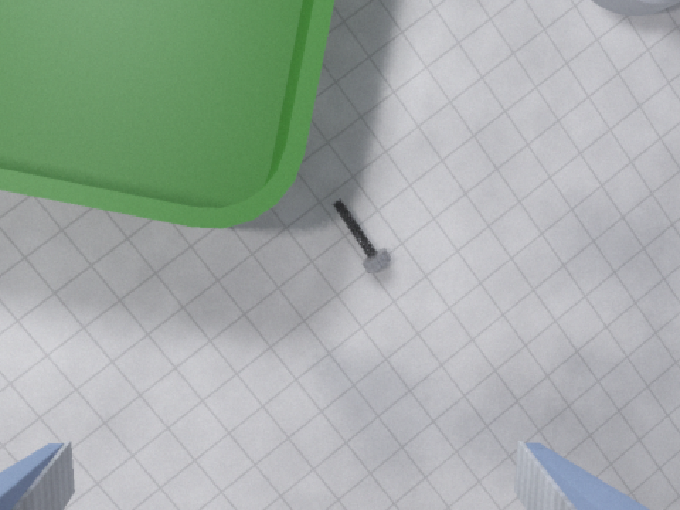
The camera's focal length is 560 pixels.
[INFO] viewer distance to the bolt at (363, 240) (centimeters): 28.5
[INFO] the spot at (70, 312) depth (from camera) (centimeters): 26.7
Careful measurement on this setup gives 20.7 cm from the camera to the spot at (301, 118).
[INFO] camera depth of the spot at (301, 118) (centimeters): 20.7
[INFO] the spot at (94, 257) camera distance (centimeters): 26.8
